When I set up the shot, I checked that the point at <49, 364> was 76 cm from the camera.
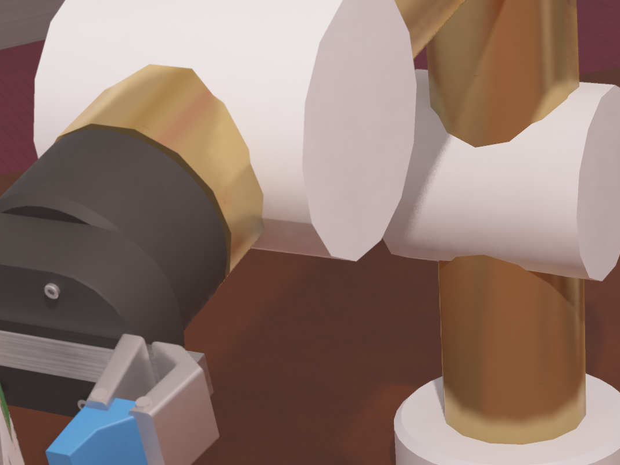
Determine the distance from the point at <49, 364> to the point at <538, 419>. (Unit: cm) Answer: 54.7 cm.
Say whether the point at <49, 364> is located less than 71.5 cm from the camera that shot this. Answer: No.
